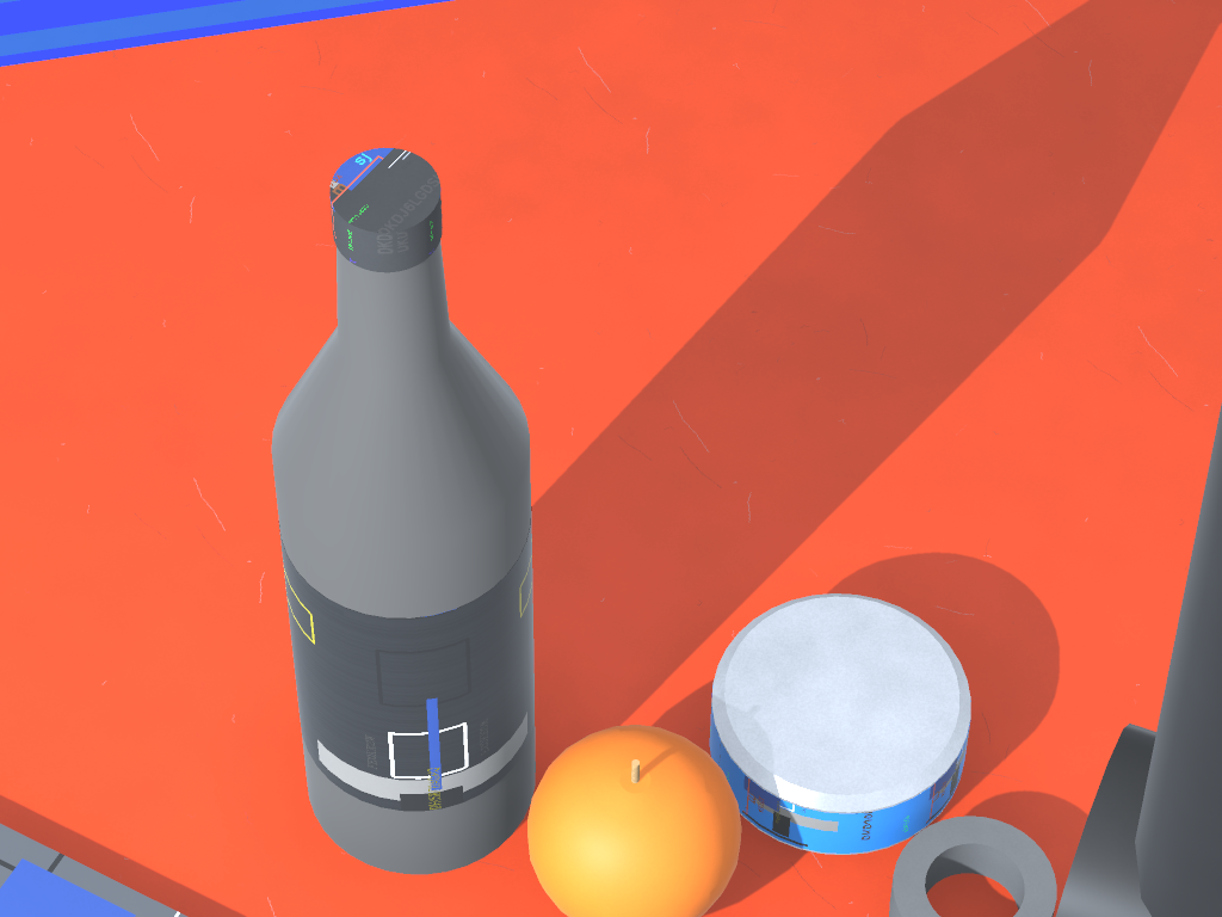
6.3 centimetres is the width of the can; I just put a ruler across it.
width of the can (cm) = 6.3
